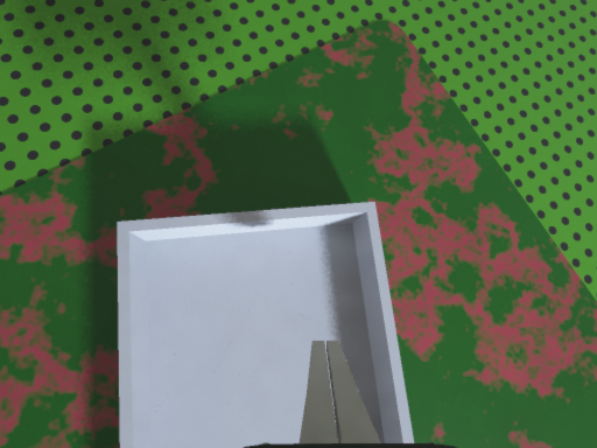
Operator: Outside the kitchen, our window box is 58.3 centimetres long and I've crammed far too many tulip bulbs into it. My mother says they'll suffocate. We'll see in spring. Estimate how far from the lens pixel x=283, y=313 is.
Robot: 17 centimetres
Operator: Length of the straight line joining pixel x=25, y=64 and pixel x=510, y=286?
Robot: 28.5 centimetres
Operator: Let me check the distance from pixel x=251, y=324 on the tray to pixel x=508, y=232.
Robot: 15.2 centimetres
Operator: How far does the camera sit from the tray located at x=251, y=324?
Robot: 16.6 centimetres
